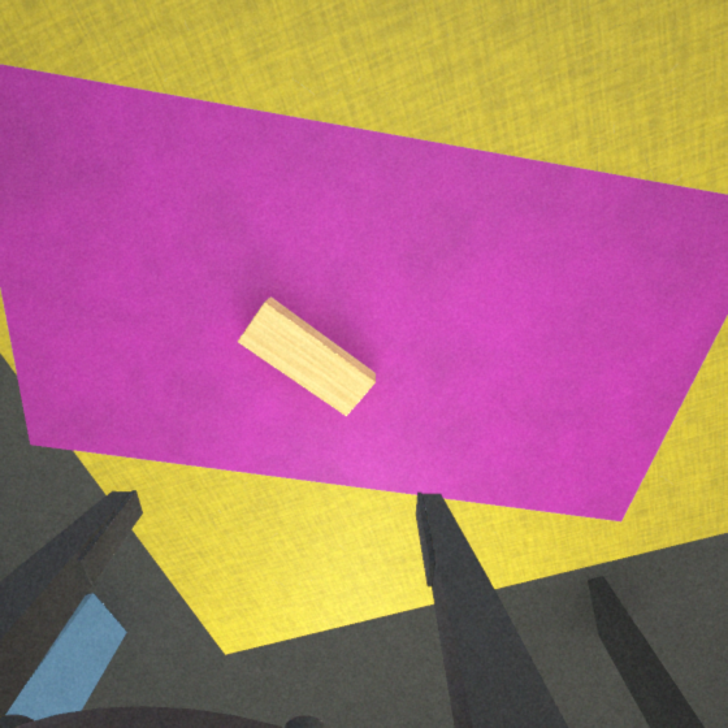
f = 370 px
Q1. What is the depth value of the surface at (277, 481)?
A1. The surface at (277, 481) sits 332 millimetres from the camera.

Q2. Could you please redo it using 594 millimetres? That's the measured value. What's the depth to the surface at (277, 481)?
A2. The camera is separated from the surface at (277, 481) by 594 millimetres.

